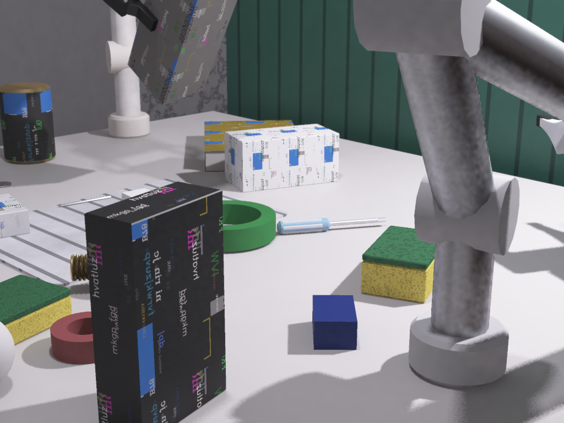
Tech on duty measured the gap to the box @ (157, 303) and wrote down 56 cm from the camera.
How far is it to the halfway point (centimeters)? It works out to 28 cm.
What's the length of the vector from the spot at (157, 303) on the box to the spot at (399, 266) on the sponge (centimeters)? 30.8 cm
